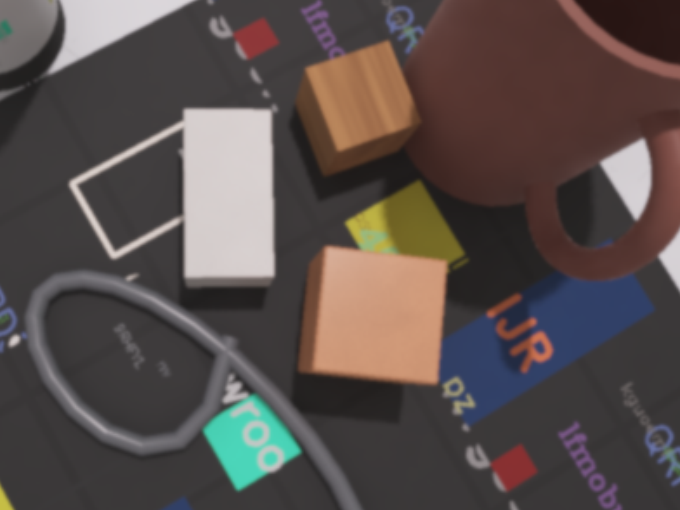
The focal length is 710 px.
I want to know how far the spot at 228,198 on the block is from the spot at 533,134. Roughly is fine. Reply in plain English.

About 10cm, straight-line.

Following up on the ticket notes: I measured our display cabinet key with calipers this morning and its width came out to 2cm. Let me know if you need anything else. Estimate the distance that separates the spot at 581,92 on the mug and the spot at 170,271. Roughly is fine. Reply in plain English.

Around 15cm.

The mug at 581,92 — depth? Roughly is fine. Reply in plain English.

The camera is 18cm from the mug at 581,92.

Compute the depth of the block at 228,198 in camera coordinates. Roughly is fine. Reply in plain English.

Roughly 24cm from the viewpoint.

